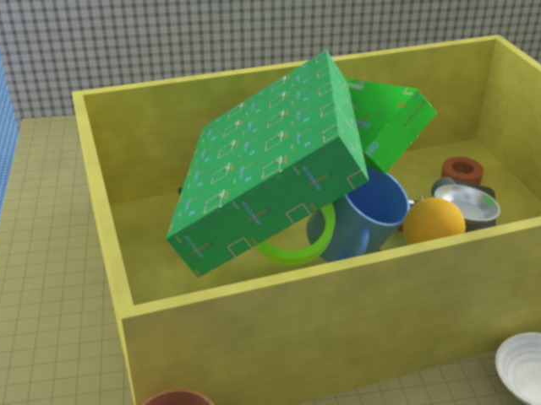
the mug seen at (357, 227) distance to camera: 76.9cm
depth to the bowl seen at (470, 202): 85.1cm
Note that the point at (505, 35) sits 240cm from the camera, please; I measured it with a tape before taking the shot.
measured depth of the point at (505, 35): 240cm
